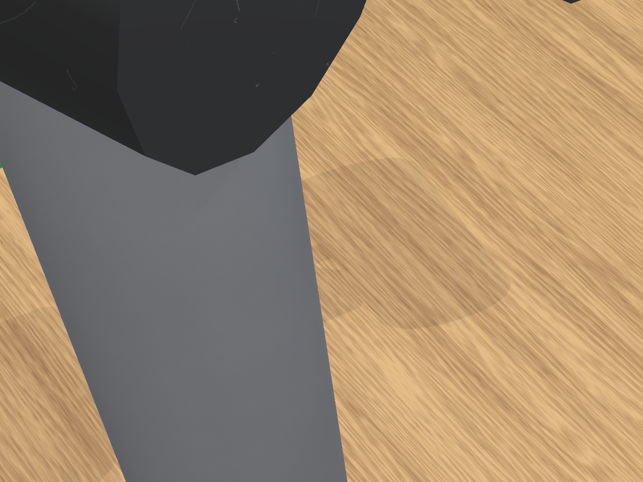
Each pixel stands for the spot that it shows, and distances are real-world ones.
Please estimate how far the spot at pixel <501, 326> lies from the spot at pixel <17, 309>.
~12.9 inches
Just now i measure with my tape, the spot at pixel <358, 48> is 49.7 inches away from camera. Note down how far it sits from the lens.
49.7 inches
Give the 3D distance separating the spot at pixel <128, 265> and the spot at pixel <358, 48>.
~34 inches
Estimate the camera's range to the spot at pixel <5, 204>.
~45.4 inches
